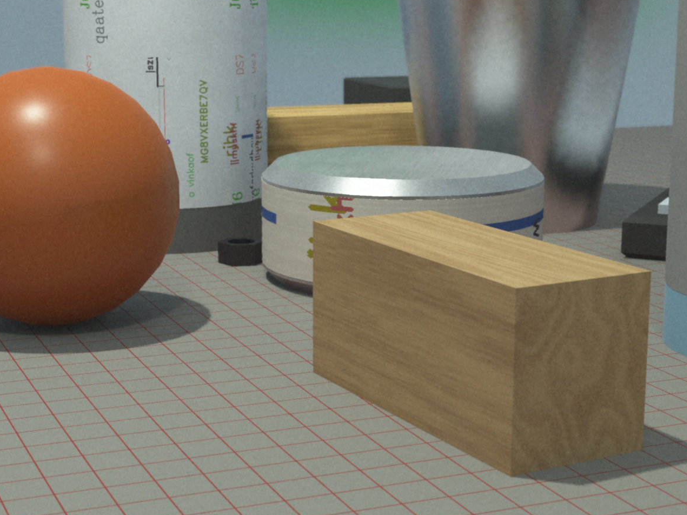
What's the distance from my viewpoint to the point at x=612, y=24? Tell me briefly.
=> 48.5 cm or so.
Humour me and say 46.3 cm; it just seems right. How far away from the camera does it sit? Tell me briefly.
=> Somewhere near 48.5 cm.
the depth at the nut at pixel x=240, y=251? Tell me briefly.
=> Roughly 44.3 cm from the viewpoint.
